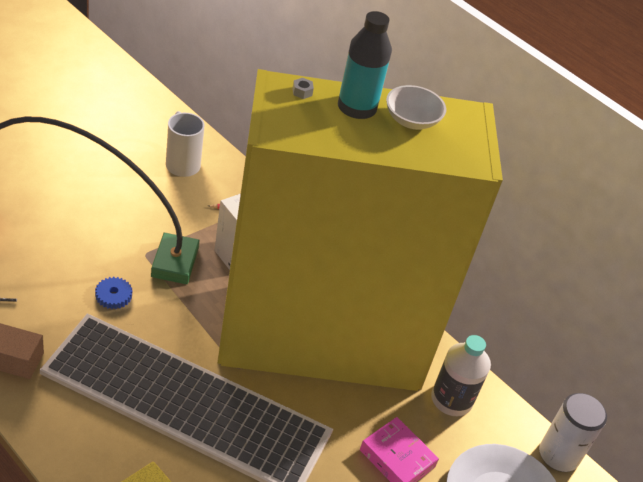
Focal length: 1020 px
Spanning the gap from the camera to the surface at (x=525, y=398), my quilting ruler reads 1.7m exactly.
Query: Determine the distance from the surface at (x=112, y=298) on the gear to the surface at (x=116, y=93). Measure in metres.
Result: Straight line: 0.42m.
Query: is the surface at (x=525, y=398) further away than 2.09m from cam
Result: Nope
